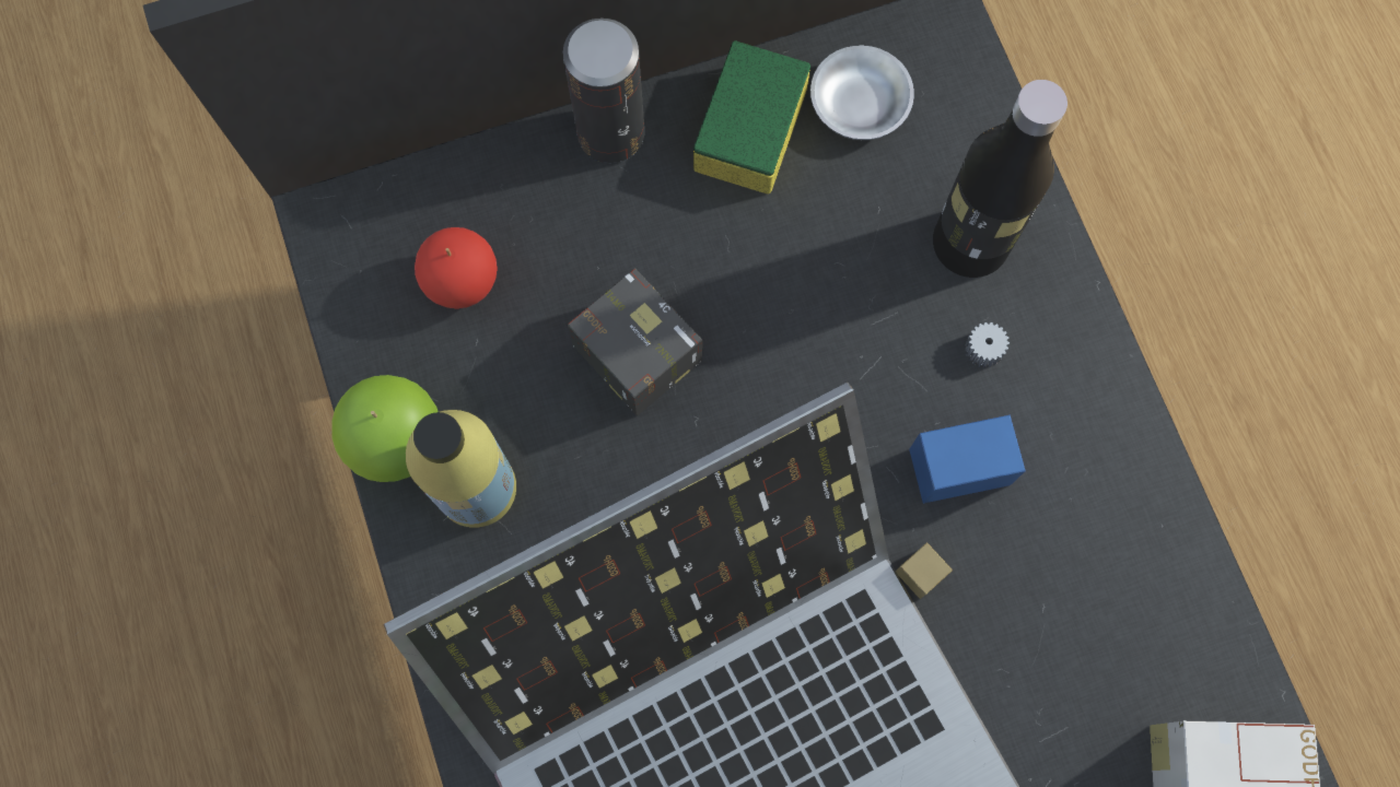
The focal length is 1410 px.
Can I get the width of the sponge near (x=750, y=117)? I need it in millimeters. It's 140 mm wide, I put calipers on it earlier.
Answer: 140
